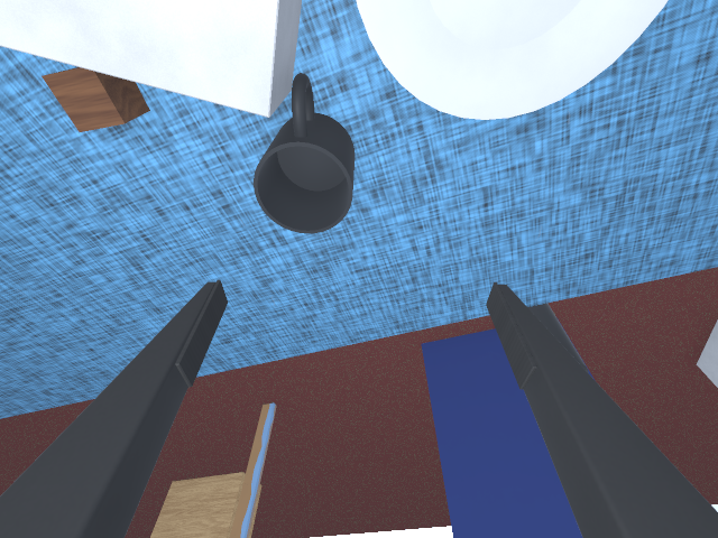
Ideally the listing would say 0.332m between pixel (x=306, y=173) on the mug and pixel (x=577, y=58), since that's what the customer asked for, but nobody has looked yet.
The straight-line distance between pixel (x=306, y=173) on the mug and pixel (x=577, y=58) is 0.239m.
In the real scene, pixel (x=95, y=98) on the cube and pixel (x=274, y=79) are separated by 0.153m, point to point.
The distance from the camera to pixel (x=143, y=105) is 0.287m.
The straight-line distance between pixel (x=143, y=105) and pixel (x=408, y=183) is 0.247m.
